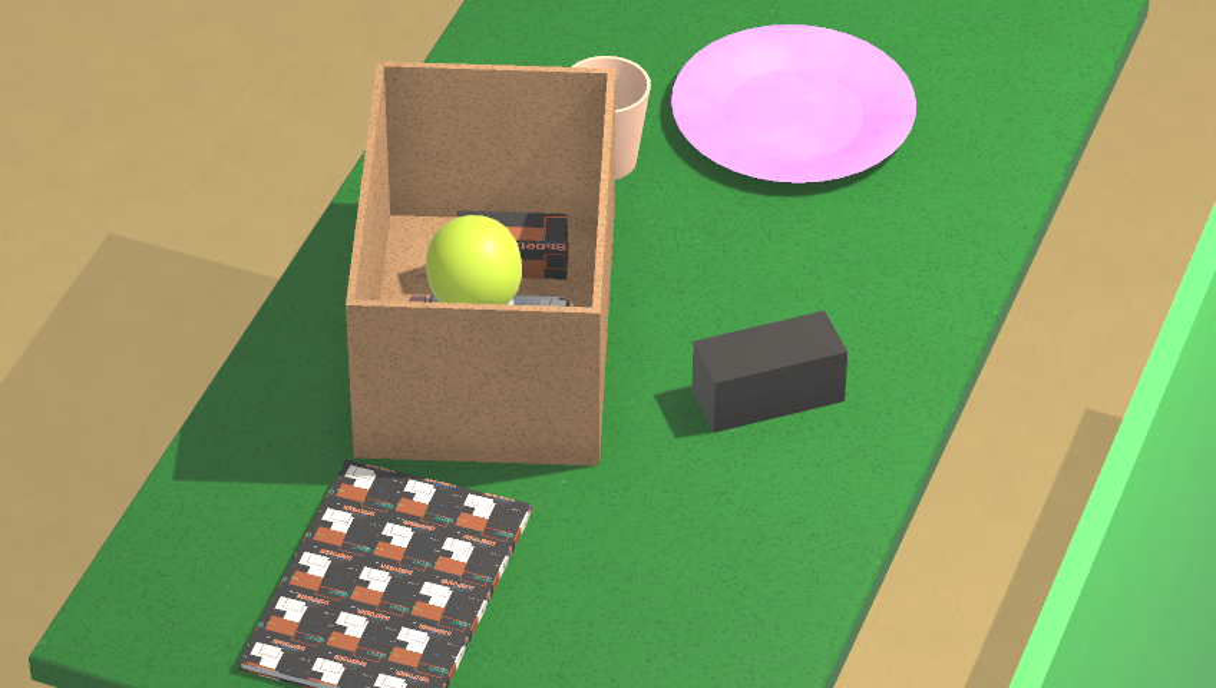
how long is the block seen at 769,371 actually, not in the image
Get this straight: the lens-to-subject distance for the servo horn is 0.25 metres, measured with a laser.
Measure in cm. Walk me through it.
Depth ≈ 334.0 cm
Edge pixels: (693, 389), (847, 353)
Size in the image = √((847 − 693)² + (389 − 353)²) = 158 px
Focal length ≈ 4080 px
Physical size = depth × size in the image / focal length = 334.0 × 158 / 4080 = 12.9 cm
